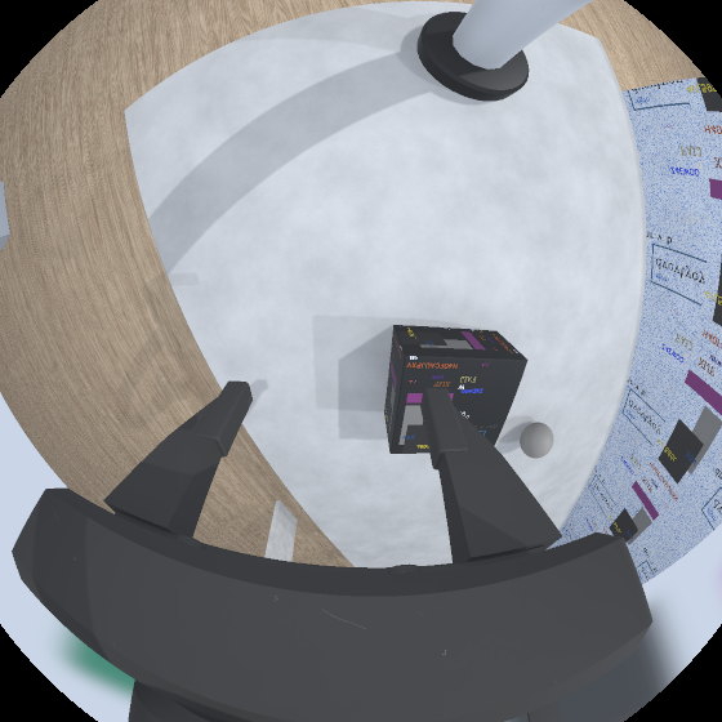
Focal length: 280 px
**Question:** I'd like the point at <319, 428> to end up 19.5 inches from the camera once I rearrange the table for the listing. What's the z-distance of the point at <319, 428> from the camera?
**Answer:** That's 10.9 inches.

